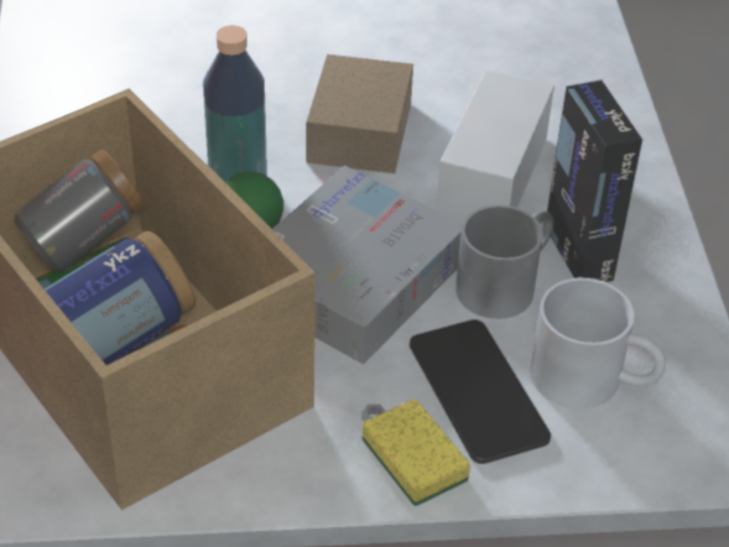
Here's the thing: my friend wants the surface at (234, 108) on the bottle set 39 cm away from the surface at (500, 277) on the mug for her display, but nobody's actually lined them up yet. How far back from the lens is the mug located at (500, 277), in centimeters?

140 cm

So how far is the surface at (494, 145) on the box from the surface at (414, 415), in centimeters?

32 cm

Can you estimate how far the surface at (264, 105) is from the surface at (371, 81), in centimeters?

16 cm

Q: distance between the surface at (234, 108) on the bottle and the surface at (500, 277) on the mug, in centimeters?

31 cm

